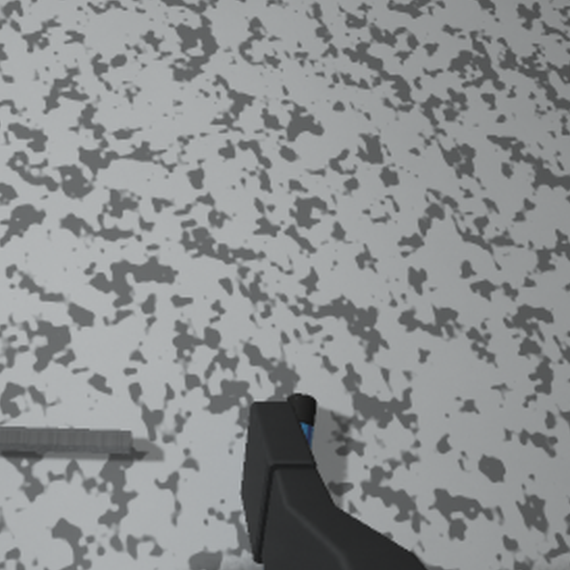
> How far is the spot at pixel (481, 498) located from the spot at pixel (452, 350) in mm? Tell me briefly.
Looks like 47 millimeters.
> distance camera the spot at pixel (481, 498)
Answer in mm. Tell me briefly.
174 millimeters.
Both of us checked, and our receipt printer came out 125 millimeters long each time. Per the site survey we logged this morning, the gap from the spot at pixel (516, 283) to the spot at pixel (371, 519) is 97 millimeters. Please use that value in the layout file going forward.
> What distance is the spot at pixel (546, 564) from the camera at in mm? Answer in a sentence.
The camera is 165 millimeters from the spot at pixel (546, 564).
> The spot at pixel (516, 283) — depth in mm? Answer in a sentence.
The depth is 205 millimeters.
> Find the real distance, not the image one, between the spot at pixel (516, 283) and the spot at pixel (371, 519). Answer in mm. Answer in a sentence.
I get 97 millimeters.
